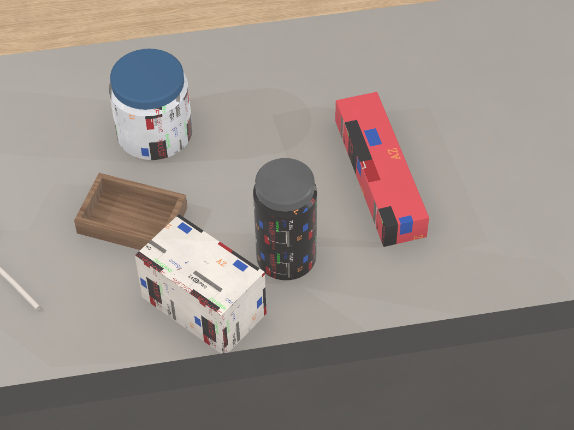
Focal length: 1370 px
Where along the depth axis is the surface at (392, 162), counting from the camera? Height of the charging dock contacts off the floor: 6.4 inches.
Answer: 59 inches
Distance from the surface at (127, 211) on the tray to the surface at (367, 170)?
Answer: 10.5 inches
